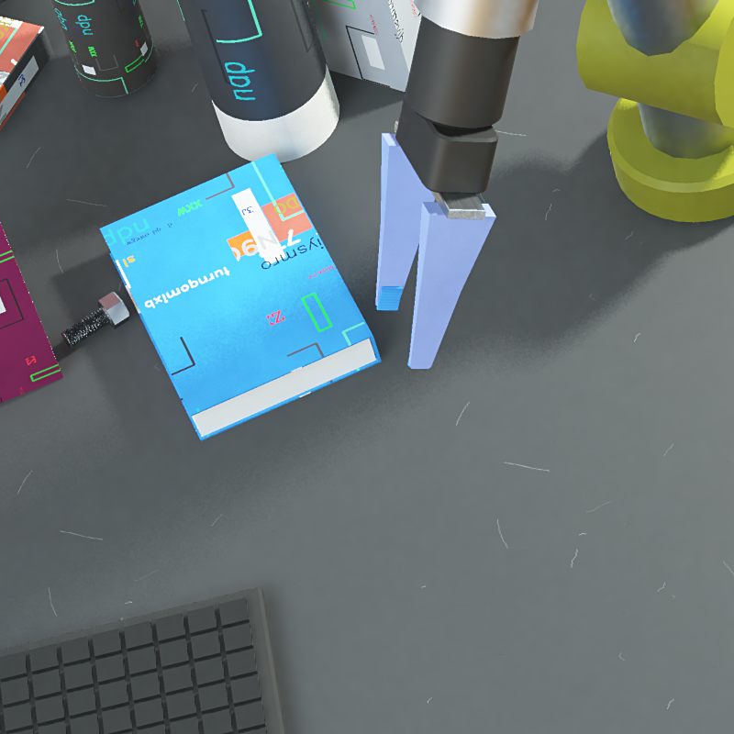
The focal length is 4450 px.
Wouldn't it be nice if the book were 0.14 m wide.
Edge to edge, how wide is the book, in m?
0.12 m
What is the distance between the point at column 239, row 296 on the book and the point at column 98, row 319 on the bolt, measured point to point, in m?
0.09 m
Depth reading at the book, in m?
2.71 m
